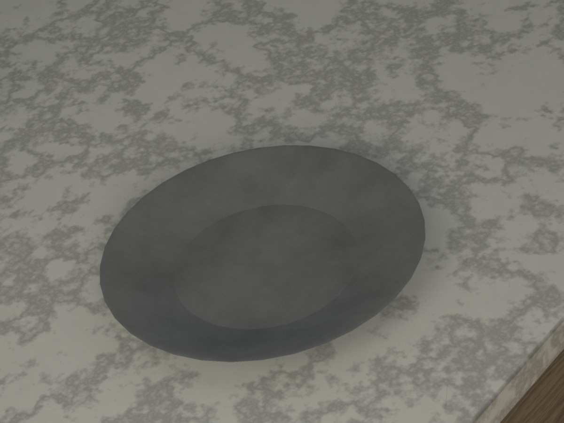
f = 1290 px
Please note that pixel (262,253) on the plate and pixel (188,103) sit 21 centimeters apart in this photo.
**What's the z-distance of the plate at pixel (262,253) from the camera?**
~85.6 centimeters

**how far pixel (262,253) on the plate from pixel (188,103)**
21 centimeters

